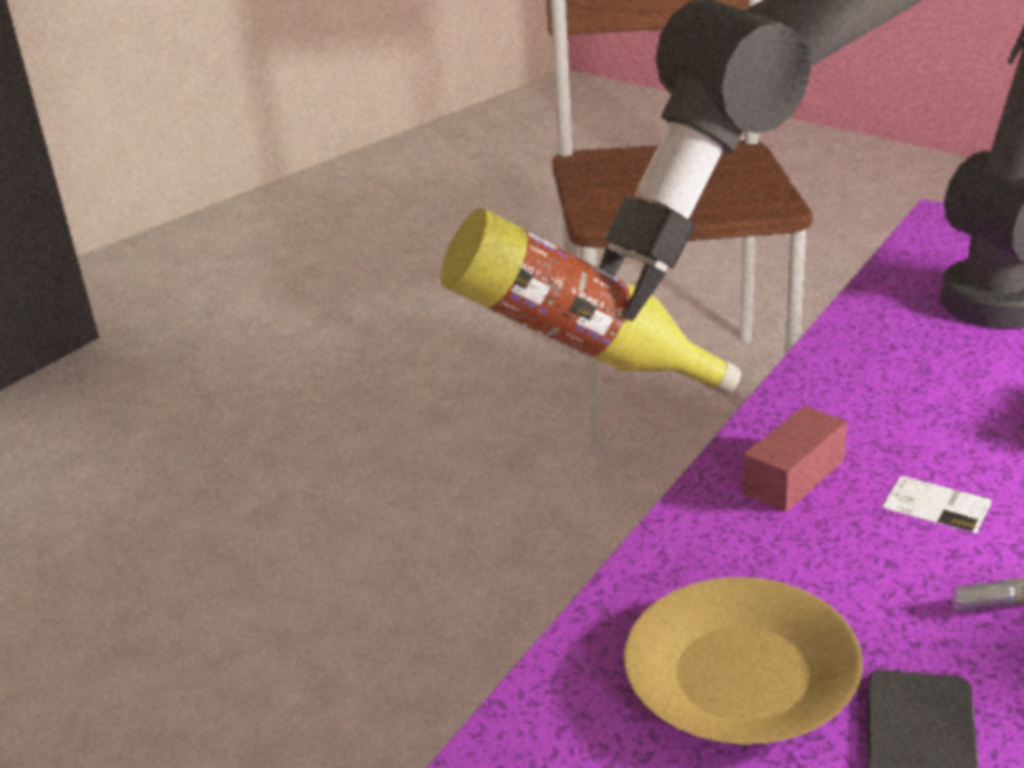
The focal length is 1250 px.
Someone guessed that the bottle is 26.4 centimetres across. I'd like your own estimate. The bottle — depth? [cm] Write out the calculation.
True size ≈ 7.1 cm
Edges: (576, 348), (612, 276)
Apparent size = sqrt((612 - 576)^2 + (348 - 276)^2) = 80 px
Distance = focal length * true size / apparent size = 1250 * 7.1 / 80 = 110.9 cm
